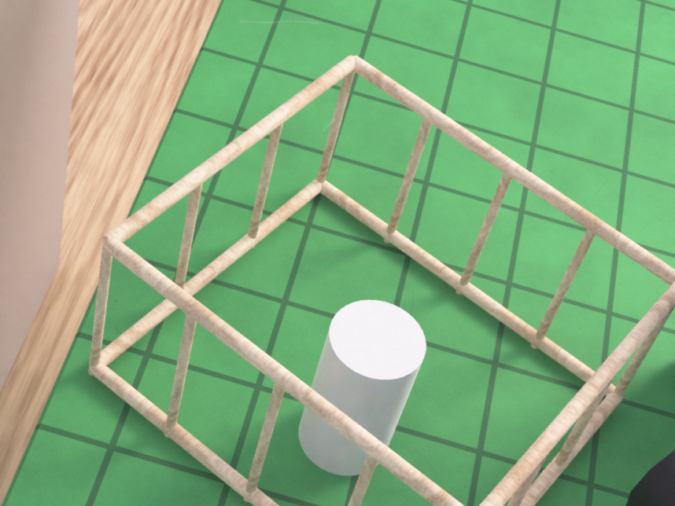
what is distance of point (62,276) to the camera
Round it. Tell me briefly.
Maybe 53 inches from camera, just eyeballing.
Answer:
67 inches.
